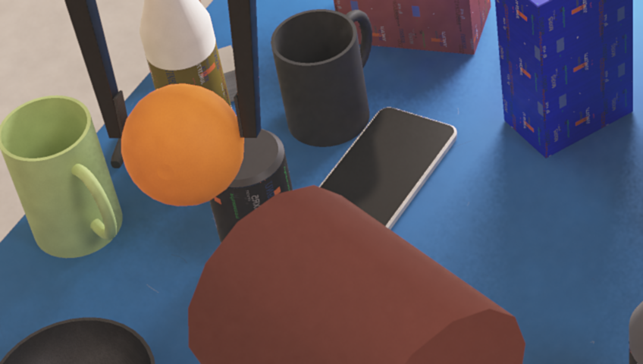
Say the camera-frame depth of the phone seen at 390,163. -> ~1.37 m
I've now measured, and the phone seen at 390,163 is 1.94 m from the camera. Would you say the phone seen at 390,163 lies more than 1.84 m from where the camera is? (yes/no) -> Yes
